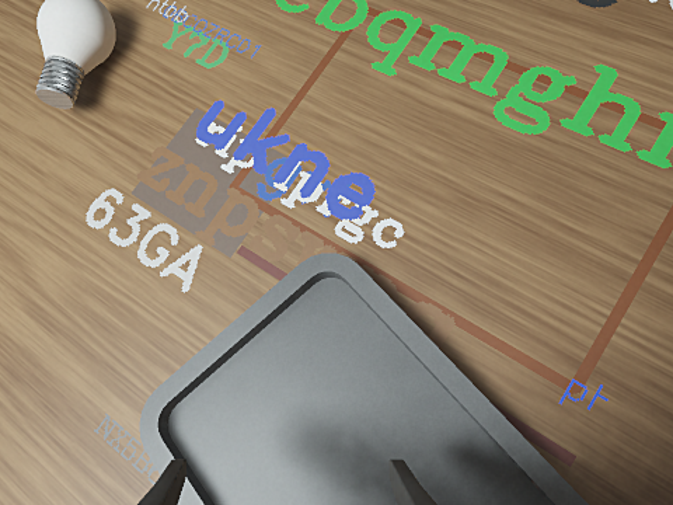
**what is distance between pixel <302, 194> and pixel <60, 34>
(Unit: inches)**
5.1

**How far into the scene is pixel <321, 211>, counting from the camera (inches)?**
8.6

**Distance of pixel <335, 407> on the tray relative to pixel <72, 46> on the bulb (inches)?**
7.5

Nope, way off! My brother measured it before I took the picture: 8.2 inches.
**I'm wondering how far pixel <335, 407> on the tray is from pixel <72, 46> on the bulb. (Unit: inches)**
8.2

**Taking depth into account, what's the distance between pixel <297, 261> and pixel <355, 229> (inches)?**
1.1

